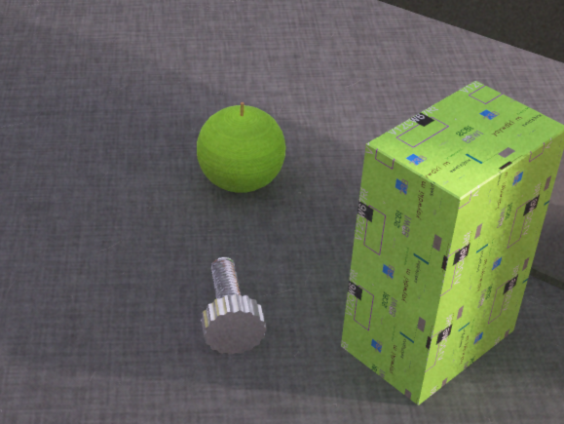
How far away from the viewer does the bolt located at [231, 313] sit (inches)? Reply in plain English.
The distance from the camera to the bolt located at [231, 313] is 24.4 in.
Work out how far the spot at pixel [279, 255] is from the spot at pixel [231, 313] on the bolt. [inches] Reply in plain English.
A straight line from the spot at pixel [231, 313] on the bolt to the spot at pixel [279, 255] would be 4.1 in long.
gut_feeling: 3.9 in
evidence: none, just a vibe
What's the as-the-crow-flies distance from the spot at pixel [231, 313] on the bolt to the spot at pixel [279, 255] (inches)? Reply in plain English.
Taking depth into account, the spot at pixel [231, 313] on the bolt and the spot at pixel [279, 255] are 4.1 in apart.
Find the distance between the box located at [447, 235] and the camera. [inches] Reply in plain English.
The camera depth at the box located at [447, 235] is 21.2 in.
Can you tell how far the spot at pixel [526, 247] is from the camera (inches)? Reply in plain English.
Relative to the camera, the spot at pixel [526, 247] sits at a depth of 24.2 in.
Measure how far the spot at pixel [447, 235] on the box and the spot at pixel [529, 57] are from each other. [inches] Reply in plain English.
A straight line from the spot at pixel [447, 235] on the box to the spot at pixel [529, 57] would be 17.1 in long.
